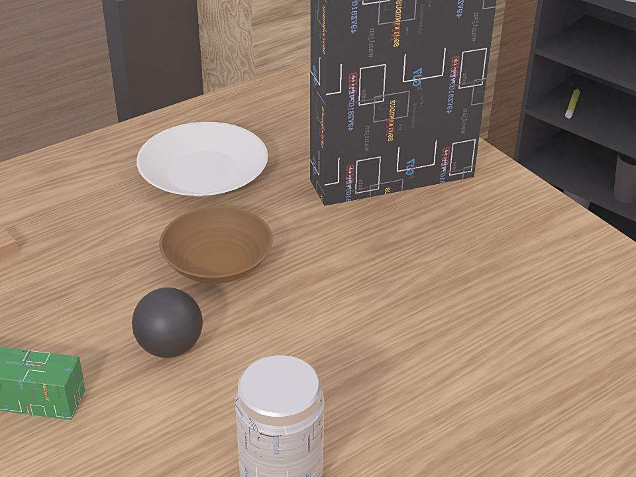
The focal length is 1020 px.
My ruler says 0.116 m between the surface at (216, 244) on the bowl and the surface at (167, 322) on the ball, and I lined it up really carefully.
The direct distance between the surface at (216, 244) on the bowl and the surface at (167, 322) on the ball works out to 0.116 m.
